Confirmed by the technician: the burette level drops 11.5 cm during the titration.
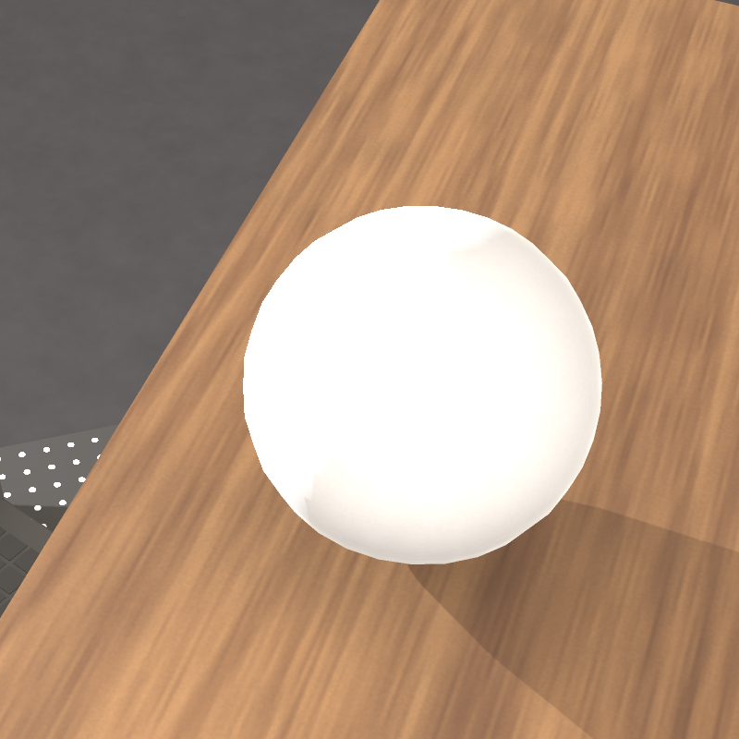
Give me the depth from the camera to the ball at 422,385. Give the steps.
Actual size ≈ 6.4 cm
Edges: (244, 385), (601, 385)
Apparent size = 601 − 244 = 357 px
Focal length ≈ 1770 px
Depth = focal length × actual size / apparent size = 1770 × 6.4 / 357 = 31.7 cm
